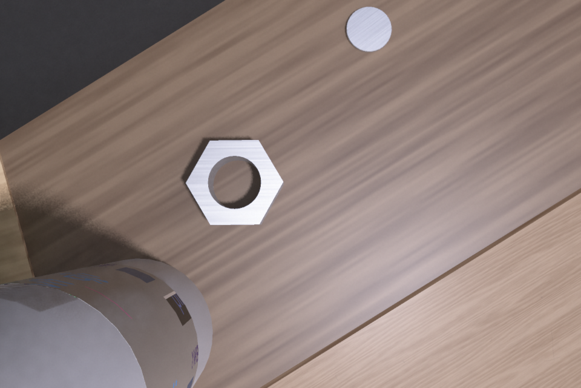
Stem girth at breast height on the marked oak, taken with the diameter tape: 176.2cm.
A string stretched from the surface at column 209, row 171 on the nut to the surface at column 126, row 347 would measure 11.1cm.
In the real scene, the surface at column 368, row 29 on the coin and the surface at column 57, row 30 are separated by 12.1cm, point to point.
